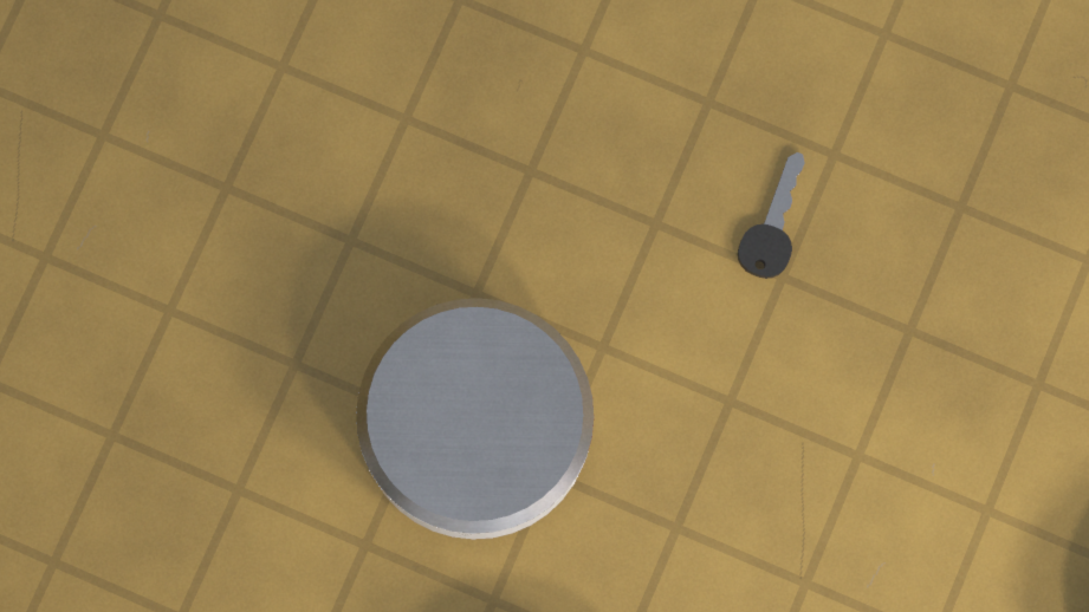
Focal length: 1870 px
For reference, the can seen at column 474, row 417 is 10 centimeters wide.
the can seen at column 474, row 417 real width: 10 centimeters
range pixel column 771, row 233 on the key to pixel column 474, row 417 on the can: 16.4 centimeters
